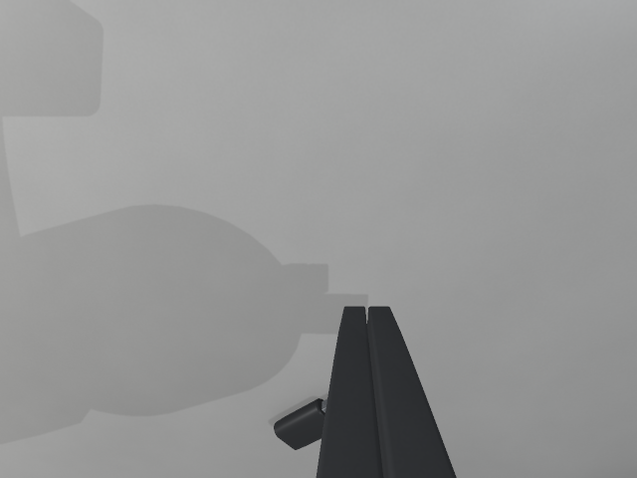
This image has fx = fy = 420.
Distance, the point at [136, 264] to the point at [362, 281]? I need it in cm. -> Approximately 8.2 cm
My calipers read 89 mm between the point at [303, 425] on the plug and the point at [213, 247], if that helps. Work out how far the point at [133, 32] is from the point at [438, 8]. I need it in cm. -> Approximately 8.1 cm
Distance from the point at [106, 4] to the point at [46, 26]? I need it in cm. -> Approximately 1.9 cm
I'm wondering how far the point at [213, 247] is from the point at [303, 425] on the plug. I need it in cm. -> 8.9 cm
